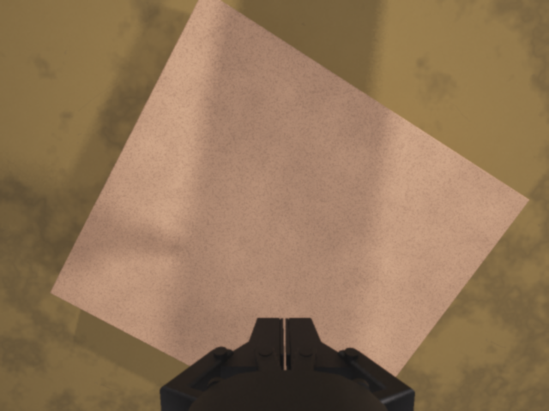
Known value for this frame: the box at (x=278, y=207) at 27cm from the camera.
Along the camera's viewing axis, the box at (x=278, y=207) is 27cm out.
